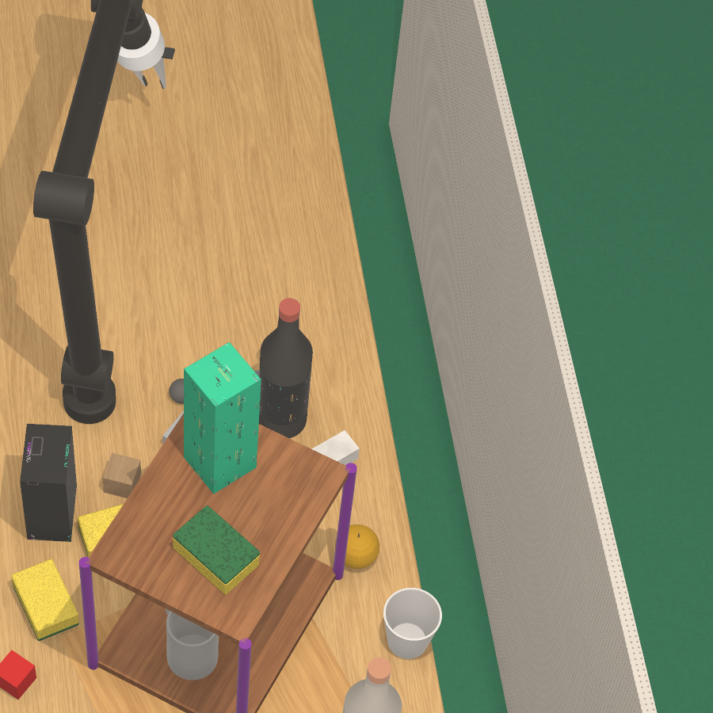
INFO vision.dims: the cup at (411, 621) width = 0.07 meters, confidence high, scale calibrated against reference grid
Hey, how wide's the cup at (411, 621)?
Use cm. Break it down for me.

True span: about 7.0 cm (from the question)
So the width is 7.0 cm.
